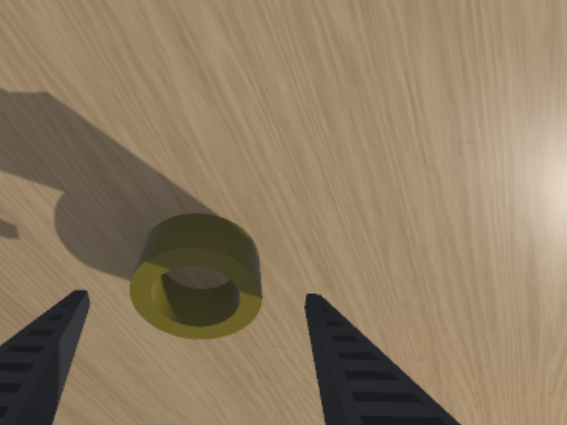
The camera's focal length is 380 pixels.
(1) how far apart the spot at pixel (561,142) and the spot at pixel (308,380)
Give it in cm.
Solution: 14.8 cm
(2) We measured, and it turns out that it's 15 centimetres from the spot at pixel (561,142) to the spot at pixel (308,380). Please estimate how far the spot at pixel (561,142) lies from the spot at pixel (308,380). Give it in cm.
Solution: 15 cm
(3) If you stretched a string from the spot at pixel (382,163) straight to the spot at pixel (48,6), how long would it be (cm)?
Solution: 11.1 cm
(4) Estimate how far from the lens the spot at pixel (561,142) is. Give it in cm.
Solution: 13.7 cm
